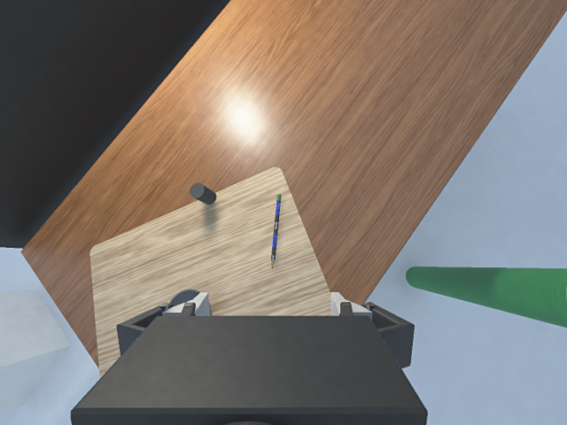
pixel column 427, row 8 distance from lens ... 47 cm
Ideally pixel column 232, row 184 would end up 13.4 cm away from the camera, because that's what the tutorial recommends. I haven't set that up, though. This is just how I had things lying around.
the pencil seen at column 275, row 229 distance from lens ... 41.5 cm
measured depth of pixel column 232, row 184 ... 46.7 cm
